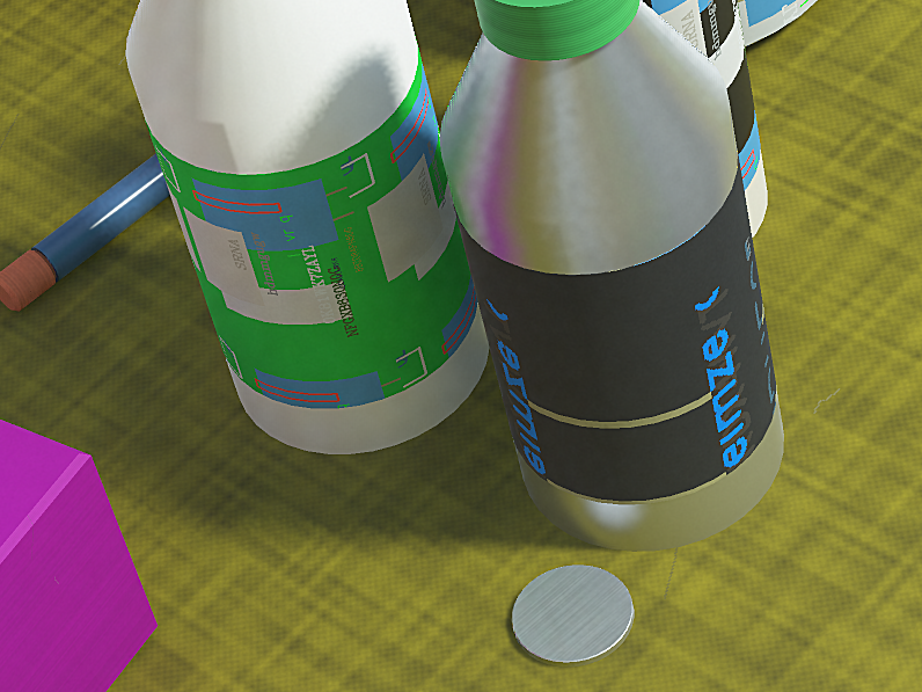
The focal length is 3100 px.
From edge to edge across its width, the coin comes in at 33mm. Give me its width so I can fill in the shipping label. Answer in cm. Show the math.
Physical size = 3.3 cm (your figure)
So the width is 3.3 cm.
